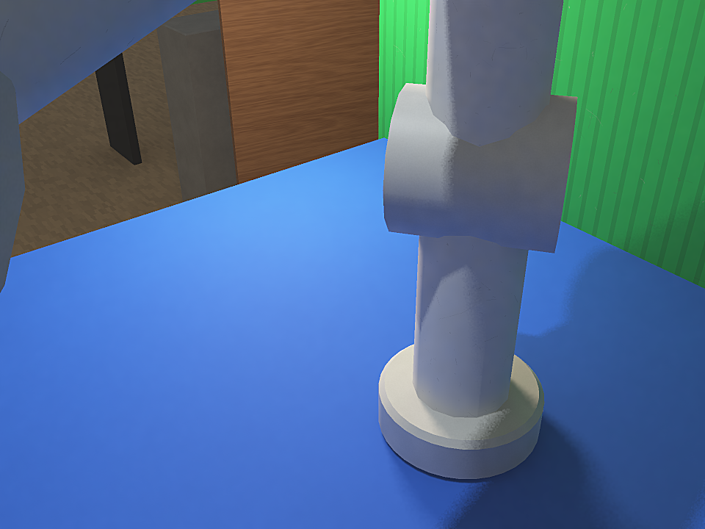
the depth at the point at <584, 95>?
69 centimetres.
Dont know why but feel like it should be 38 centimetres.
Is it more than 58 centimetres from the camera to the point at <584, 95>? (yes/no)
Yes.
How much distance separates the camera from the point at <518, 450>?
47 centimetres.
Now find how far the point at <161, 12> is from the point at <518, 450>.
38 centimetres.
